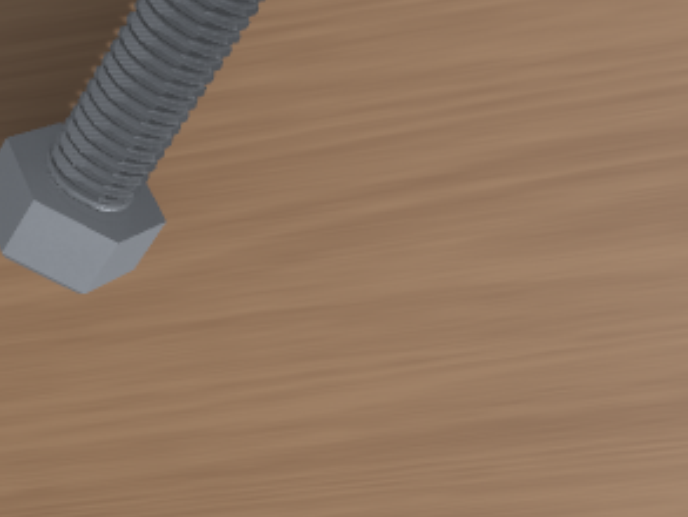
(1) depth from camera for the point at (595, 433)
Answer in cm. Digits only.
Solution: 24.4
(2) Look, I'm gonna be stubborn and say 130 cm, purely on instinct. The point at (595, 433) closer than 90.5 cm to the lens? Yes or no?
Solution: Yes.
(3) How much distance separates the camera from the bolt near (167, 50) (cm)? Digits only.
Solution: 17.6
